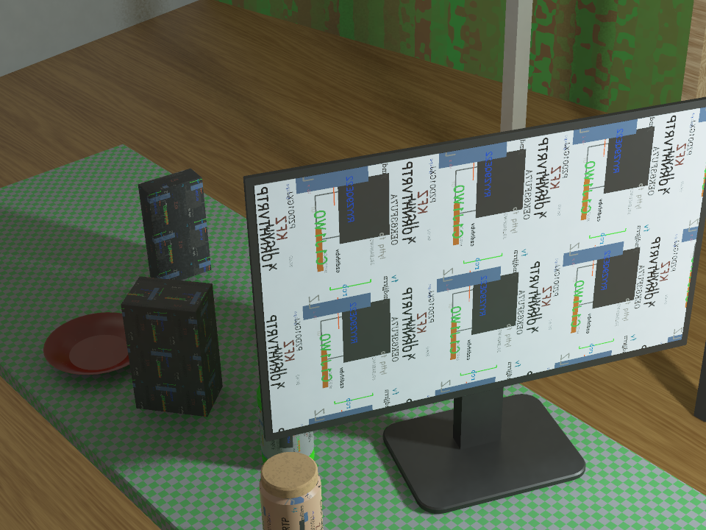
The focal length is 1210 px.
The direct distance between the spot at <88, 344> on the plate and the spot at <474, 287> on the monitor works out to 0.64m.
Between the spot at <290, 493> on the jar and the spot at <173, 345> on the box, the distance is 0.34m.
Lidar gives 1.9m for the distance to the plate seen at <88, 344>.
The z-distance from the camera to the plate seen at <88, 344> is 1.9m.
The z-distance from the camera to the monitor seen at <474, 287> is 1.51m.
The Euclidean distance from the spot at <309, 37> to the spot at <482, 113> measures 1.13m.
